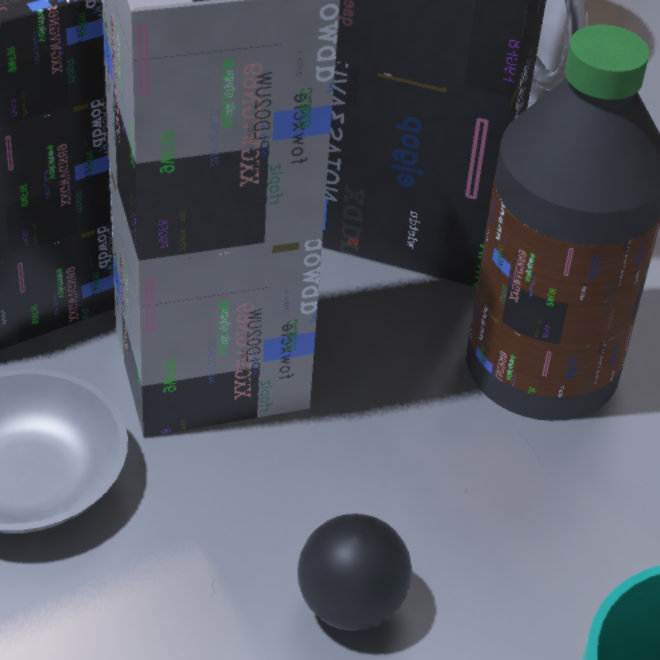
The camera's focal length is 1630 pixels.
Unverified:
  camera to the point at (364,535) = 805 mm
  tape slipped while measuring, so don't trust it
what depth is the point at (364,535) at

That's 597 mm.

